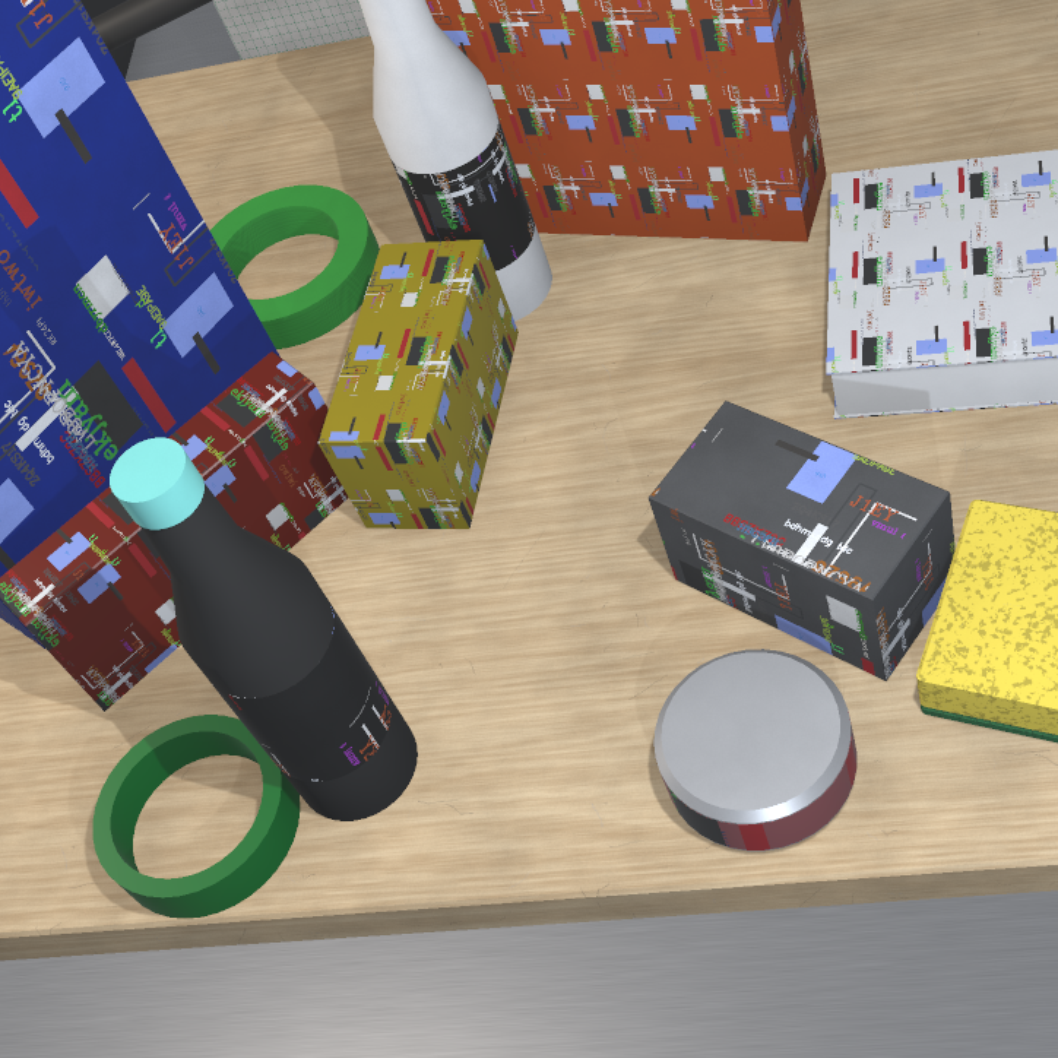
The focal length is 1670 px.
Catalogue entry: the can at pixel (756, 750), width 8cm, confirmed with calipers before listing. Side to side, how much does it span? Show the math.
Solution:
Physical size ≈ 8.0 cm, as given
Answer: 8.0 cm
